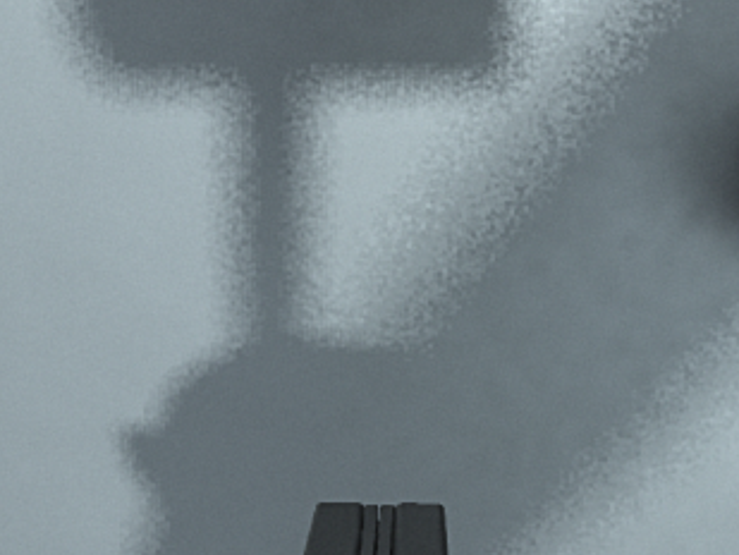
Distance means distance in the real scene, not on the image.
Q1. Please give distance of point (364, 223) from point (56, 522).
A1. Approximately 12.3 cm.

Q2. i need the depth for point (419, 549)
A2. Approximately 13.1 cm.

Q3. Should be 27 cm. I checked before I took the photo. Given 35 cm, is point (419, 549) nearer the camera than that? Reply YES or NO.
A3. YES.

